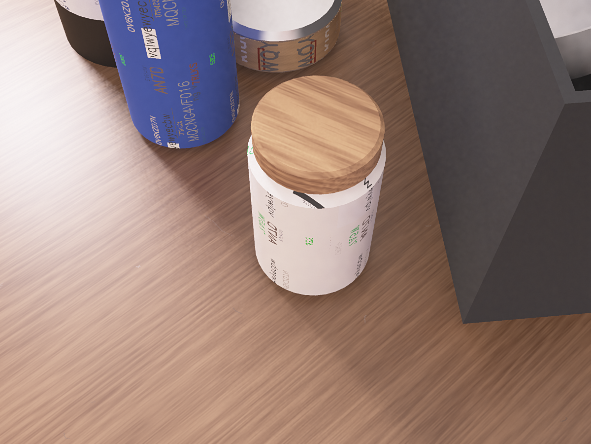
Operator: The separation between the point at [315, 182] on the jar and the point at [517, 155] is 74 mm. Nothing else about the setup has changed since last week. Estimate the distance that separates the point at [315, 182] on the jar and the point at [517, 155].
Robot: 74 mm.
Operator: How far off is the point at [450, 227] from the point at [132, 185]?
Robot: 168 mm.
